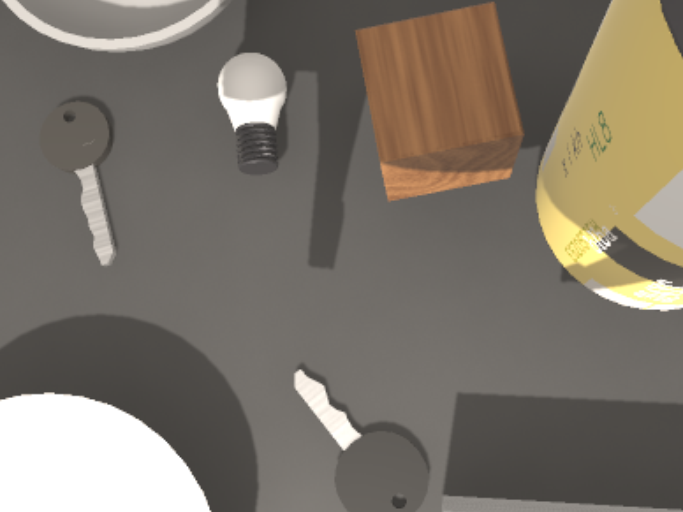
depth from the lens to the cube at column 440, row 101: 18.4 centimeters
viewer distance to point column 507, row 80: 18.3 centimeters
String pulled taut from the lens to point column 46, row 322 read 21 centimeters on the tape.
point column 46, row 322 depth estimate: 21 centimeters
